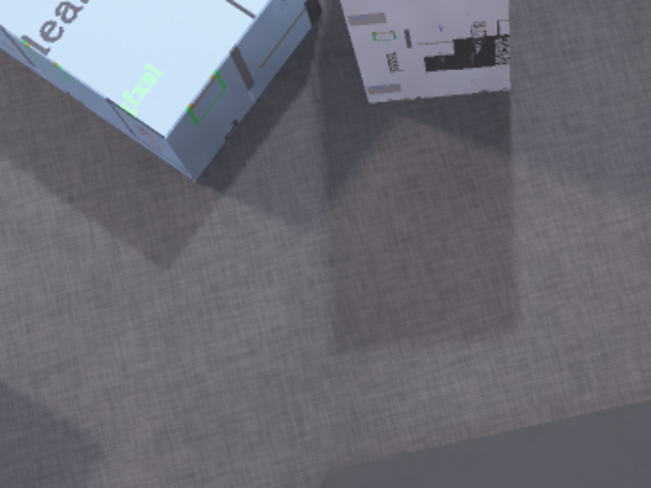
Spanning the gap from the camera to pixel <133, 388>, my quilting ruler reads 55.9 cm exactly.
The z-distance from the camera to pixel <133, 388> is 55.9 cm.
